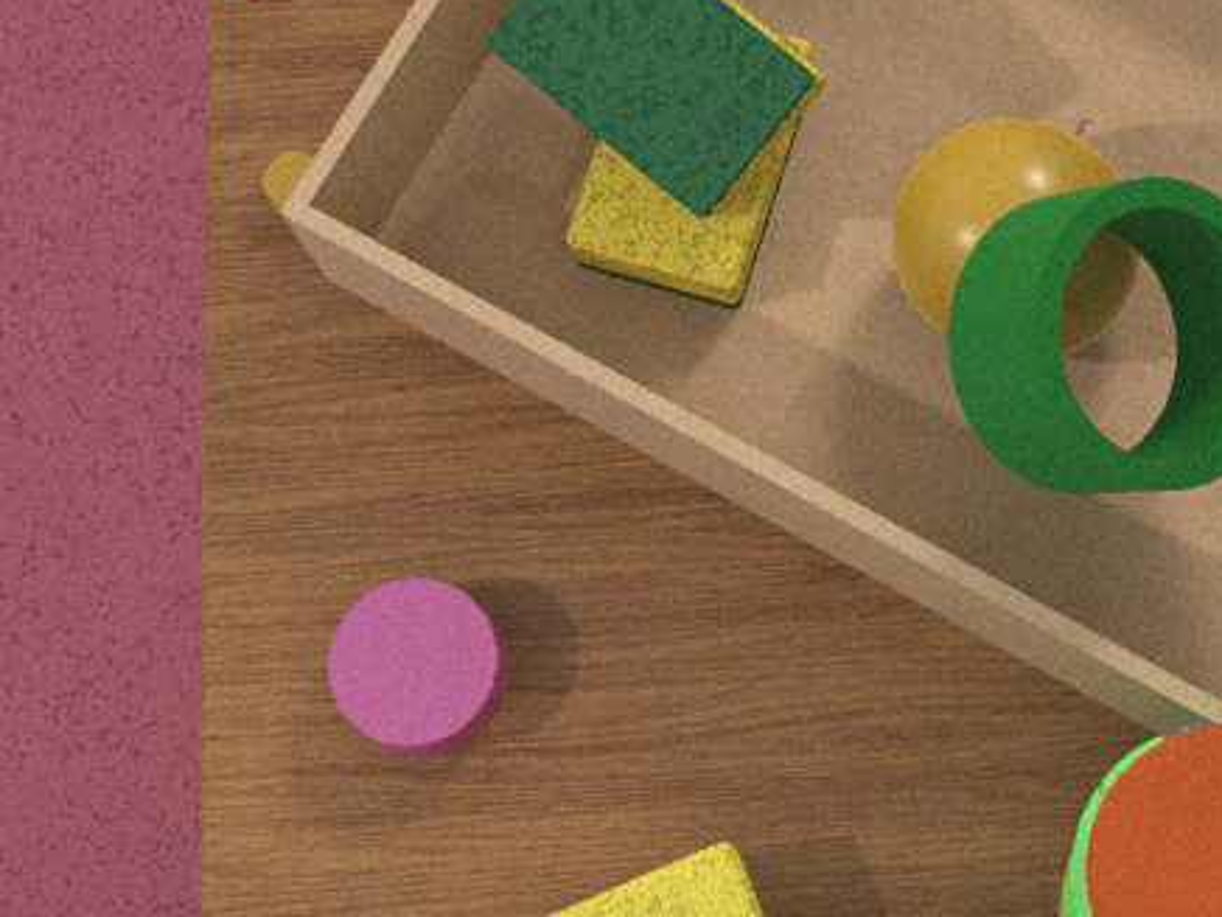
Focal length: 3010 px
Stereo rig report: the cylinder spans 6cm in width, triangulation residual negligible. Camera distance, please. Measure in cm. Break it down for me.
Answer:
Actual size = 6.0 cm, as given
Opposite edges: (355, 603), (480, 728)
Apparent size = √((480 - 355)² + (728 - 603)²) = 177 px
Depth = focal length × actual size / apparent size = 3010 × 6.0 / 177 = 102.0 cm
